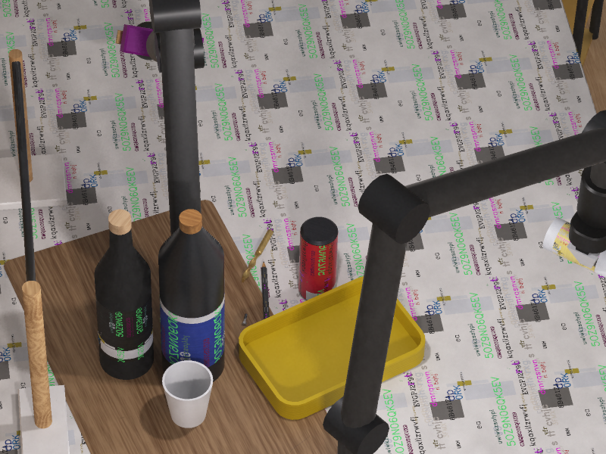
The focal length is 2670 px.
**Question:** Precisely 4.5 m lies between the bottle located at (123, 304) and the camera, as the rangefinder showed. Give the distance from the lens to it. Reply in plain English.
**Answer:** 4.5 m.

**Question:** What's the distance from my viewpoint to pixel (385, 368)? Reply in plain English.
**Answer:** The camera is 4.64 m from pixel (385, 368).

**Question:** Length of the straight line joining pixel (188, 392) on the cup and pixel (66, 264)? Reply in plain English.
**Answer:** Straight line: 0.38 m.

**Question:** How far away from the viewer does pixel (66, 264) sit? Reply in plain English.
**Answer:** Depth: 4.83 m.

